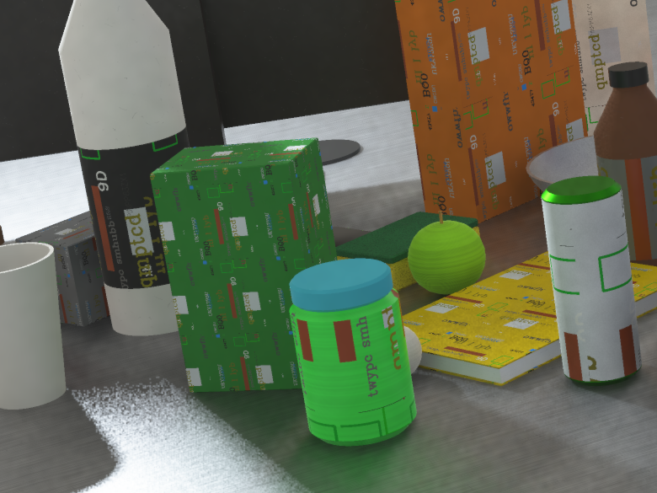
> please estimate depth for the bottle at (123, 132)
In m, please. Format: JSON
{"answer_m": 1.54}
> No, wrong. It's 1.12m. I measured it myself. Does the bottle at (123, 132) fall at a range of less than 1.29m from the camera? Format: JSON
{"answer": true}
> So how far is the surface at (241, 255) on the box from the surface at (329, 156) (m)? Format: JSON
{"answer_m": 0.49}
